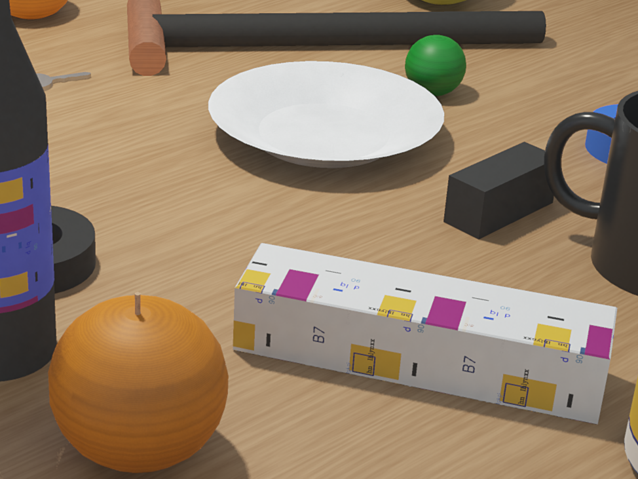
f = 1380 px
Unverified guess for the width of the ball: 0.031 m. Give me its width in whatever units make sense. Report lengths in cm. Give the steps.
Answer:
Depth ≈ 96.0 cm
Endpoints: (411, 47), (462, 79)
Size in pixels = sqrt((462 - 411)^2 + (79 - 47)^2) = 60 px
Real size = depth * size in pixels / focal length = 96.0 * 60 / 1380 = 4.2 cm
